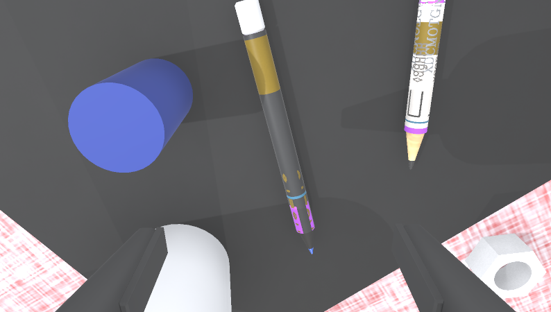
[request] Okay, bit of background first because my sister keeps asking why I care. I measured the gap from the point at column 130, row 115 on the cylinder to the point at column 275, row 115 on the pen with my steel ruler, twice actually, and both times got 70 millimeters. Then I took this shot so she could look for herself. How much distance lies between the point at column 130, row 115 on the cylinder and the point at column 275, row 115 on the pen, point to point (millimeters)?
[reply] 70 millimeters.
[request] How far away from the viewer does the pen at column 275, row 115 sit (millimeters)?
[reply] 176 millimeters.
